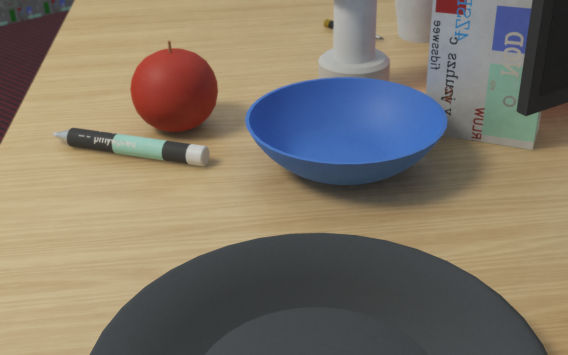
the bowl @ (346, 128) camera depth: 0.629 m.
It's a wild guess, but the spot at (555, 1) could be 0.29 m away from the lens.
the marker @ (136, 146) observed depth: 0.6 m.
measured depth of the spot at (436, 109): 0.582 m.
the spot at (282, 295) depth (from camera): 0.436 m.
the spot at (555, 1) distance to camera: 0.41 m.
